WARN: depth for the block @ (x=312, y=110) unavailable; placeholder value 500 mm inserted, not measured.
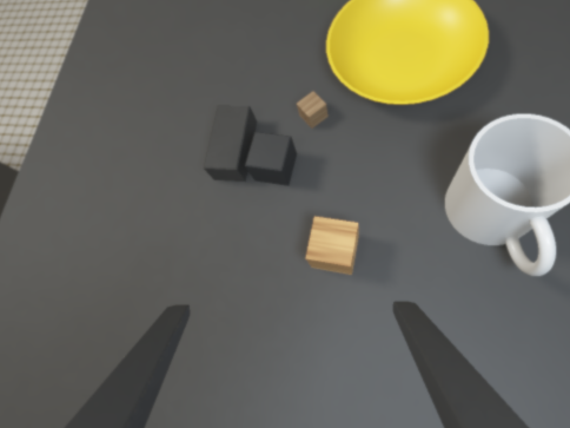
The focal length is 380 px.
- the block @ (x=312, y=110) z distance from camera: 394 mm
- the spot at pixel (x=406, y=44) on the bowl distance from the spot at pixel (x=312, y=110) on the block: 136 mm
